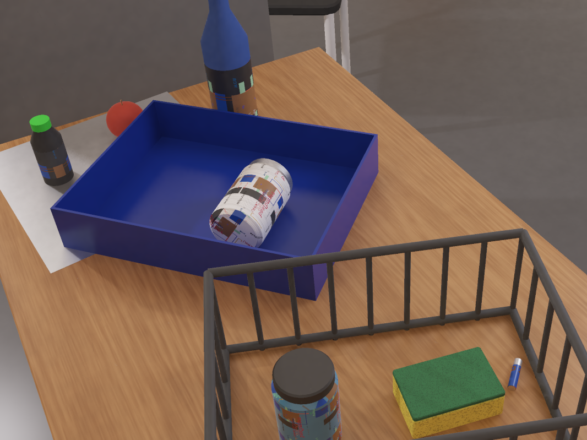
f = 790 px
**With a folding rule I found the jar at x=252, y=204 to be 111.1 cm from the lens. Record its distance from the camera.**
It's 111.1 cm away.

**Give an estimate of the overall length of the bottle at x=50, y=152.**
It's 11.9 cm long.

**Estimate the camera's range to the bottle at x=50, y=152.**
The camera is 125.1 cm from the bottle at x=50, y=152.

